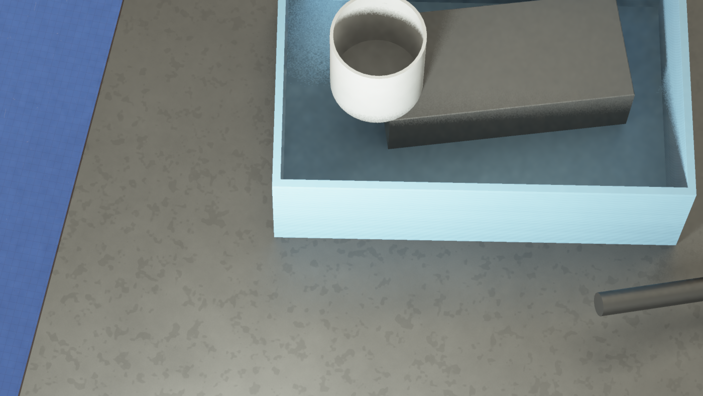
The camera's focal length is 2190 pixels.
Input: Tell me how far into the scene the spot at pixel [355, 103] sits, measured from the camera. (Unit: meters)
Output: 2.01 metres
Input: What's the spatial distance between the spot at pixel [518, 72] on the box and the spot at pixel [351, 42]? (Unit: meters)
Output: 0.16 metres
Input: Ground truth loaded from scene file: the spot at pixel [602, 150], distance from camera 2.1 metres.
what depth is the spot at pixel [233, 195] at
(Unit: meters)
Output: 2.08 metres
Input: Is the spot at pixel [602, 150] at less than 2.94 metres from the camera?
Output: yes
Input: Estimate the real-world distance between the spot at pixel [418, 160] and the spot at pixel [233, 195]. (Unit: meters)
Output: 0.18 metres
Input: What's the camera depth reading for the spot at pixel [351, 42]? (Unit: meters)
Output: 2.05 metres
